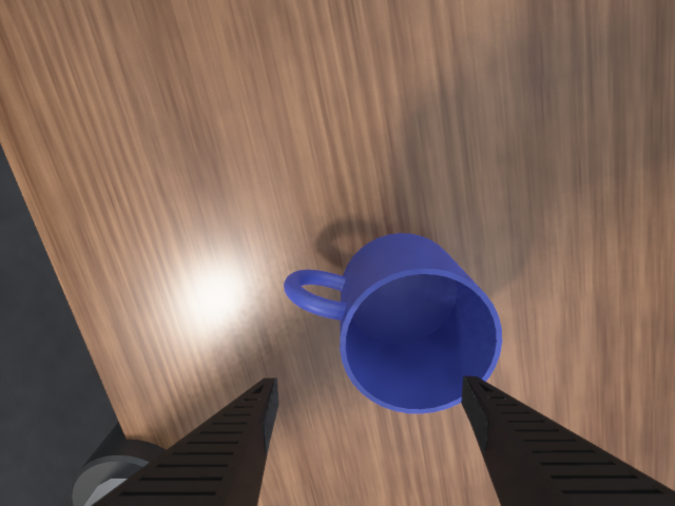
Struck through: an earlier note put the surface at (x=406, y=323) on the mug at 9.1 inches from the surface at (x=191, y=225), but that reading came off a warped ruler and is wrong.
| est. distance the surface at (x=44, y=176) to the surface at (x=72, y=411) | 20.8 inches |
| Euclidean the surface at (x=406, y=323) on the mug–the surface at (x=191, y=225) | 6.6 inches |
